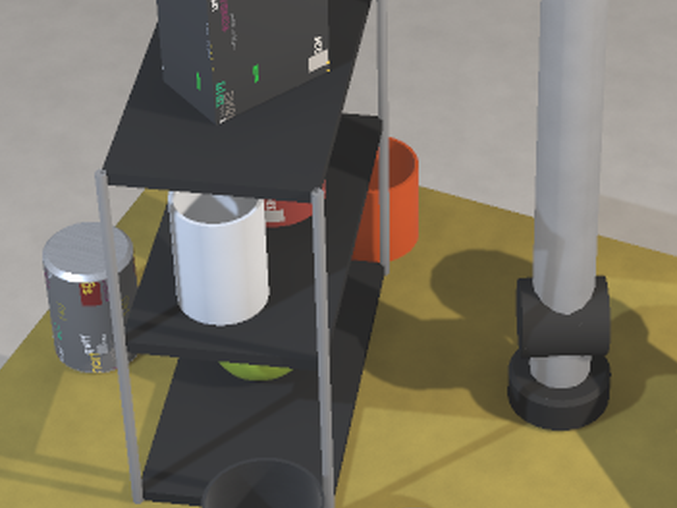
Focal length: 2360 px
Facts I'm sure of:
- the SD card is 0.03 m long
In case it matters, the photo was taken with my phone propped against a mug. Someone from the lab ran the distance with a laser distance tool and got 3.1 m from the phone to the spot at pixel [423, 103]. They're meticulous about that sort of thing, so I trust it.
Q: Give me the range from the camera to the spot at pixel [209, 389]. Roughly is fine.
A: about 1.8 m
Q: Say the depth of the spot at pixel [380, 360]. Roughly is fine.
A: about 1.8 m
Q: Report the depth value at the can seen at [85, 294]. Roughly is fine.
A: about 1.8 m
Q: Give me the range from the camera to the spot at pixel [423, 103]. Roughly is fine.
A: 3.1 m
